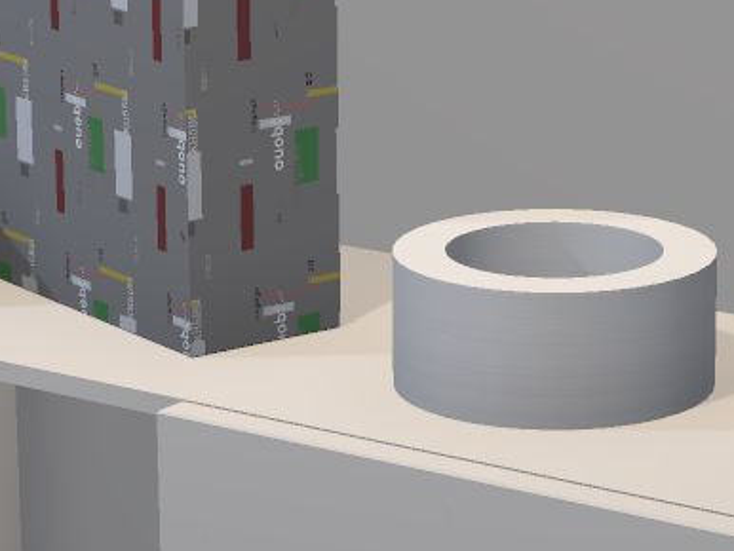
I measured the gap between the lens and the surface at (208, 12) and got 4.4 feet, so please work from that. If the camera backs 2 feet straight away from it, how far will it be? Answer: 6.4 feet.
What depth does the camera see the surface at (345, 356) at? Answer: About 4.5 feet.
